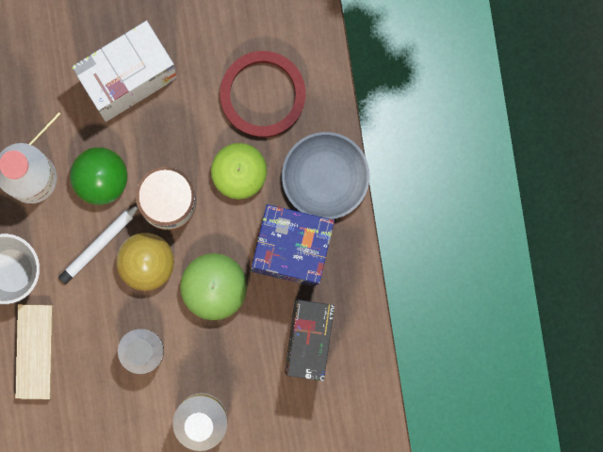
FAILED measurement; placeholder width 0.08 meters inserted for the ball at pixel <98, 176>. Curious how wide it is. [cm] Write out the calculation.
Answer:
Distance ≈ 279.2 cm
Endpoints: (78, 155), (119, 196)
Apparent span = √((119 − 78)² + (196 − 155)²) = 58 px
Focal length ≈ 2440 px
True span = distance × apparent span / focal length = 279.2 × 58 / 2440 = 6.6 cm
